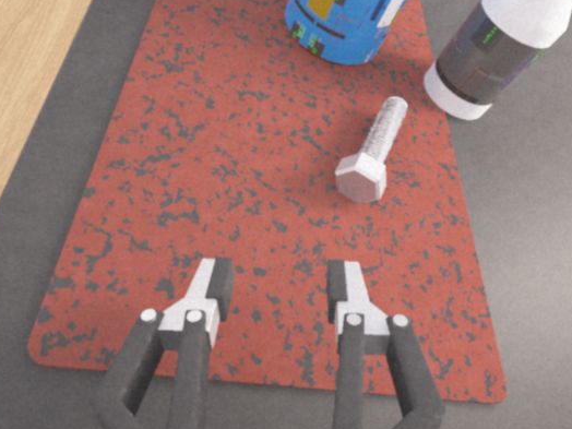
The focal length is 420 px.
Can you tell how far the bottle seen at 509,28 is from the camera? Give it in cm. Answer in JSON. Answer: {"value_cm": 24.5}
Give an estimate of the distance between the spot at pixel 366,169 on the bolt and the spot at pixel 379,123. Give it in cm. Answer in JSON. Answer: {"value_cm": 4.7}
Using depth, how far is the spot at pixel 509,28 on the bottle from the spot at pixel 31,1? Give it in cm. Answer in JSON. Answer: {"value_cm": 155.9}
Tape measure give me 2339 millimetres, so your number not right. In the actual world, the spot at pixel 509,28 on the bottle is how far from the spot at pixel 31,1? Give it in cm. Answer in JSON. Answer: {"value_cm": 233.9}
